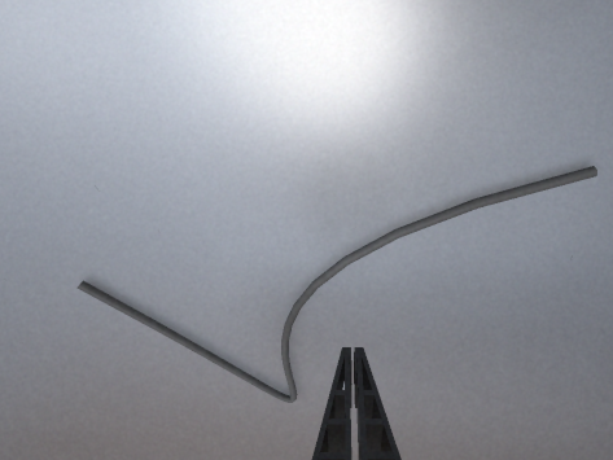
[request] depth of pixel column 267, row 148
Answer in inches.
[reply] 4.8 inches
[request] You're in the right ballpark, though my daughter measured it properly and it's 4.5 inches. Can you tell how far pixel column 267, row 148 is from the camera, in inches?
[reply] 4.5 inches
